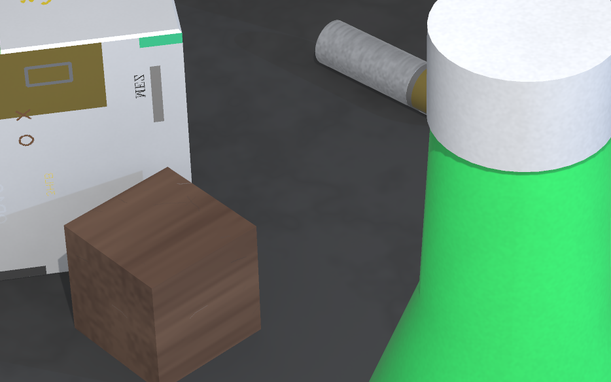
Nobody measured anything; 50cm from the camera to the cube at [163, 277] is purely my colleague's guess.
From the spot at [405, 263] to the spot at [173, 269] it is 8cm.
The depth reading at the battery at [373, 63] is 76cm.
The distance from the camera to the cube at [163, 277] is 65cm.
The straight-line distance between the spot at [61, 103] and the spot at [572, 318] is 29cm.
